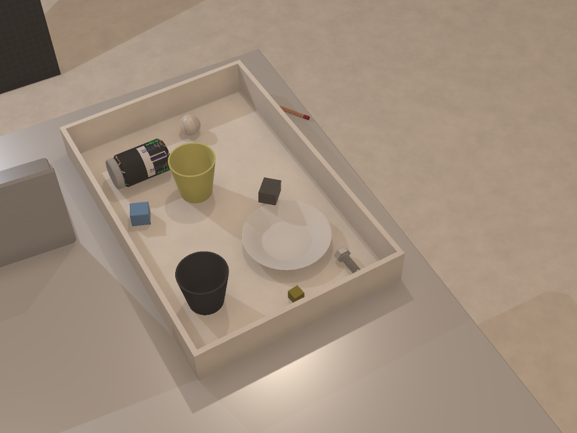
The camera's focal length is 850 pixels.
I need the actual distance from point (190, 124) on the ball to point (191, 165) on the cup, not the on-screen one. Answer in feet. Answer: 0.4 feet
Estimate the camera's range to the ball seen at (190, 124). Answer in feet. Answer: 5.6 feet
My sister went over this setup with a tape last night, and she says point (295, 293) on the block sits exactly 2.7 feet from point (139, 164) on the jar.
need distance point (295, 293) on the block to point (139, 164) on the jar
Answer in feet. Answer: 2.7 feet
